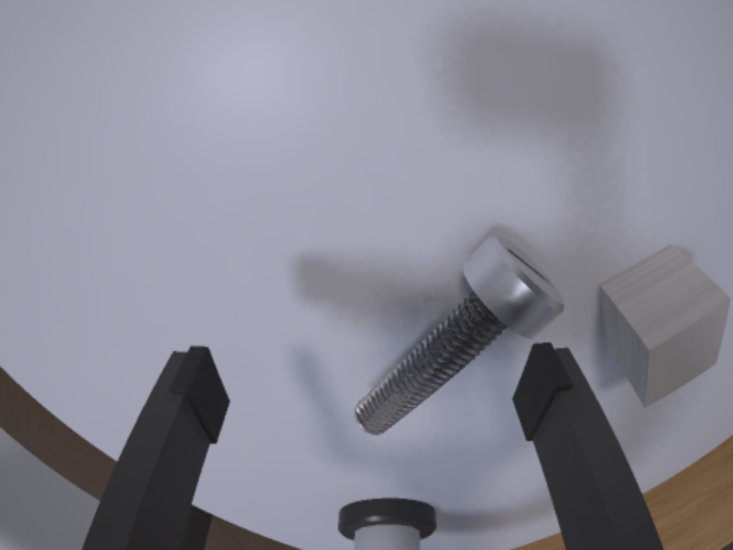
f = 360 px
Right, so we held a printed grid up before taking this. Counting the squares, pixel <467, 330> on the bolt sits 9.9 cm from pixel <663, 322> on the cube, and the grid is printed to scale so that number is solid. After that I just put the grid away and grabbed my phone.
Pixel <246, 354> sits 20.3 cm from the camera.
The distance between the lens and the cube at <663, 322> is 12.7 cm.
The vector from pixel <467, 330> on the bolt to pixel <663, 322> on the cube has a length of 9.9 cm.
